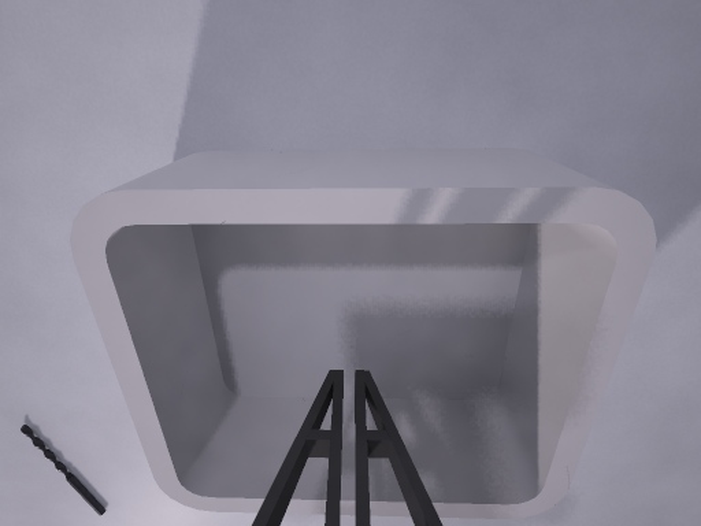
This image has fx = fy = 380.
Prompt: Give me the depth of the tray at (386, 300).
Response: 4.8 inches

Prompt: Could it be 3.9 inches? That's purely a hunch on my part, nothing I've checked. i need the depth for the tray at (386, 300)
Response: 4.8 inches

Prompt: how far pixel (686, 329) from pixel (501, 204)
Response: 4.3 inches

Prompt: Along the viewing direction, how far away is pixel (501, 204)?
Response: 2.7 inches

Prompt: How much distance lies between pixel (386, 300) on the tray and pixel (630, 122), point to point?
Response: 3.2 inches

